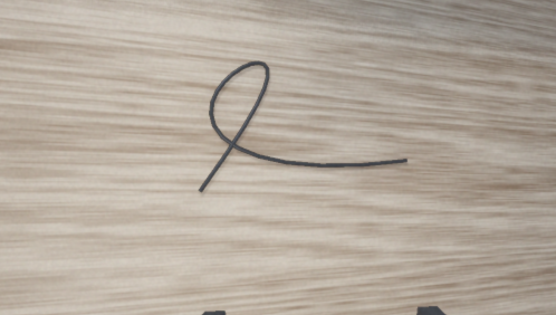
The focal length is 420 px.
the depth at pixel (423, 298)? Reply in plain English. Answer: 43.6 cm from the camera.
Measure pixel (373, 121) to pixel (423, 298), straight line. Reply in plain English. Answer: My estimate is 19.6 cm.
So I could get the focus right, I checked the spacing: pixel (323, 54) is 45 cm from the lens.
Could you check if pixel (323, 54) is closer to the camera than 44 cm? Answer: no
